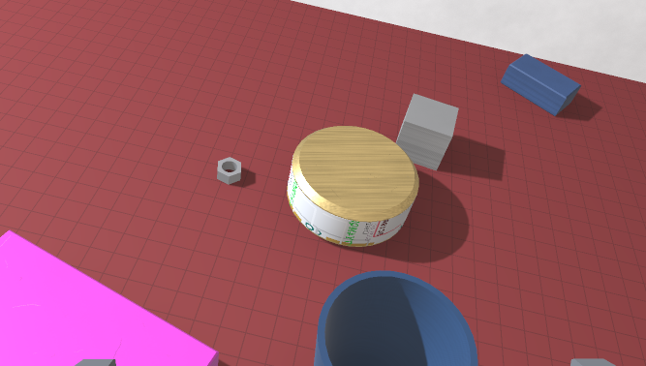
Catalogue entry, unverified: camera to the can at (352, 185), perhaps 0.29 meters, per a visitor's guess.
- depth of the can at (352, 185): 0.35 meters
